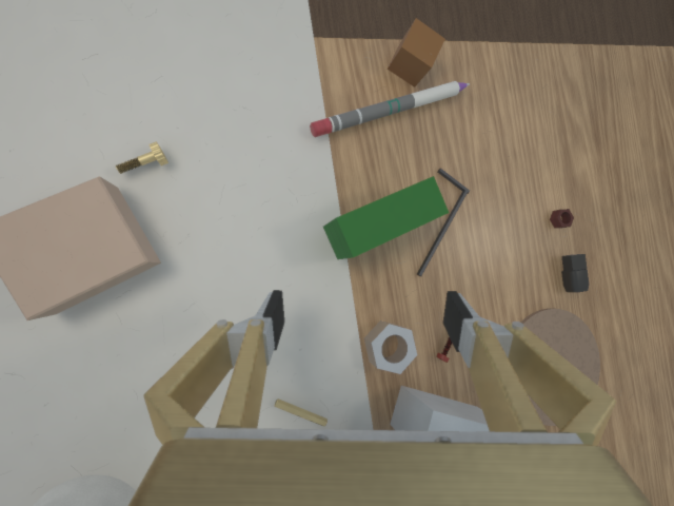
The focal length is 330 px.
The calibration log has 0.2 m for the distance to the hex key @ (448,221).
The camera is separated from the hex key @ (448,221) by 0.2 m.
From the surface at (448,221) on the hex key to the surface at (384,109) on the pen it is 0.076 m.
